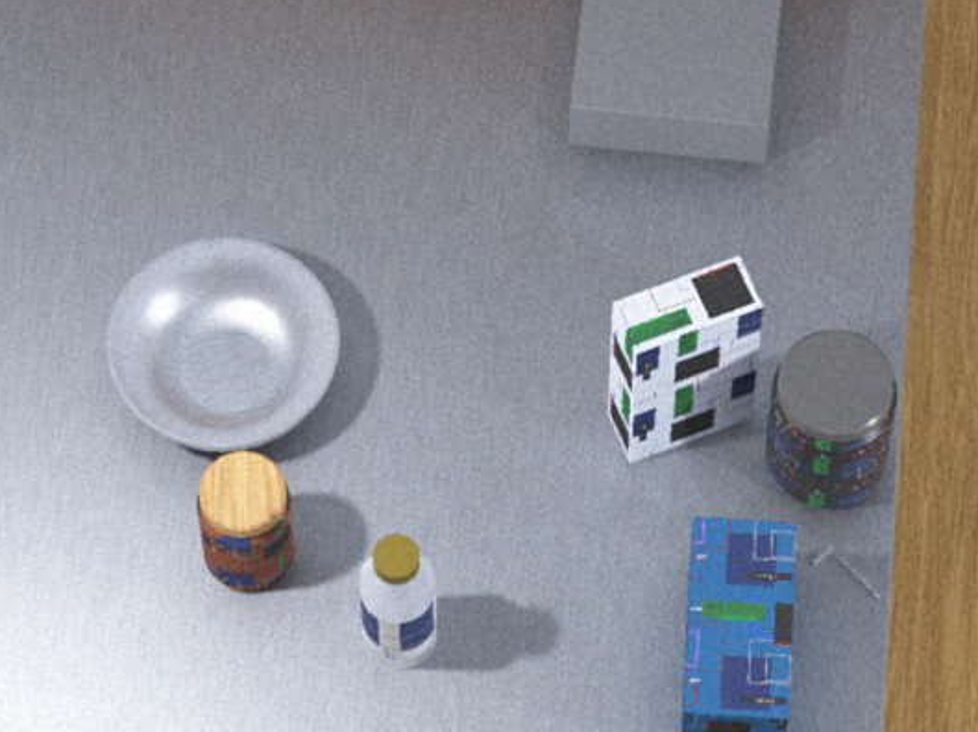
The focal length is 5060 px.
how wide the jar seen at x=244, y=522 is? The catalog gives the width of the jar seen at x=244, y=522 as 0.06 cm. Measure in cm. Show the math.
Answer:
0.06 cm can't be right, so I'll go by the picture.
Distance from the camera ≈ 325.6 cm
Edge pixels: (199, 527), (291, 514)
Apparent size = √((291 - 199)² + (527 - 514)²) = 93 px
Real size = distance from the camera · apparent size / focal length = 325.6 · 93 / 5060 = 6.0 cm
